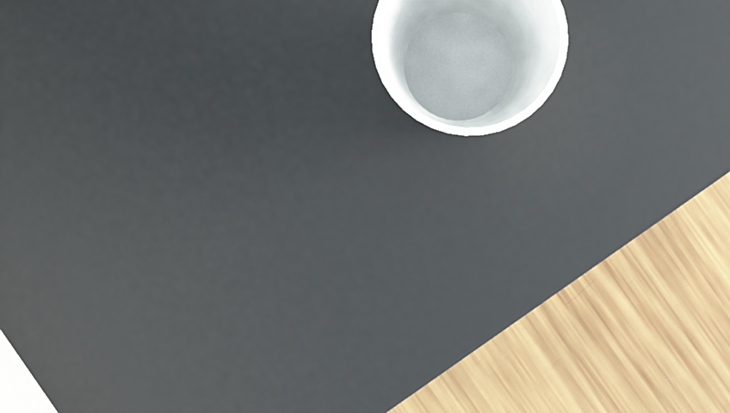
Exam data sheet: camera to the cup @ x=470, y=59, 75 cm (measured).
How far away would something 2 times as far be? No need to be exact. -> 150 cm.
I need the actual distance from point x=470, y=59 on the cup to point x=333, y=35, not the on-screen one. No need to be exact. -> Around 5 cm.
